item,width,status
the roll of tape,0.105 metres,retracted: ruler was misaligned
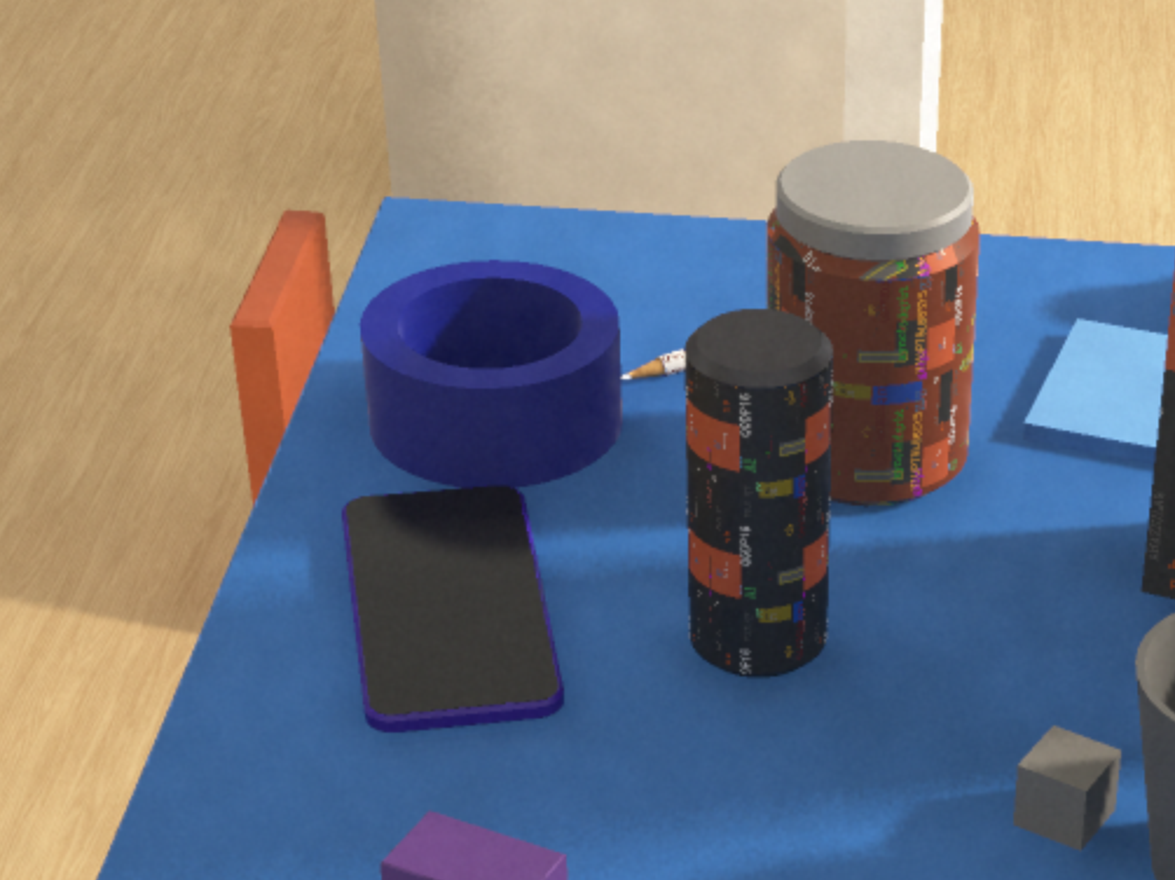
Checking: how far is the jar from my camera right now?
around 1.125 metres
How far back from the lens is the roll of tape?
around 1.16 metres
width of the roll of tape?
around 0.102 metres
